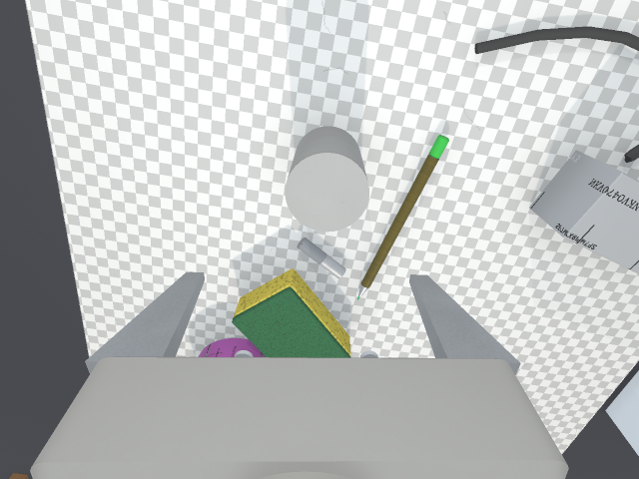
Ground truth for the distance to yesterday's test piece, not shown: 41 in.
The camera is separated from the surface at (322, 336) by 12 in.
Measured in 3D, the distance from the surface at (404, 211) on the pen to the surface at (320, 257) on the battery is 3 in.
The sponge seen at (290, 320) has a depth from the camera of 12 in.
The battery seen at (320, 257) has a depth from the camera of 12 in.
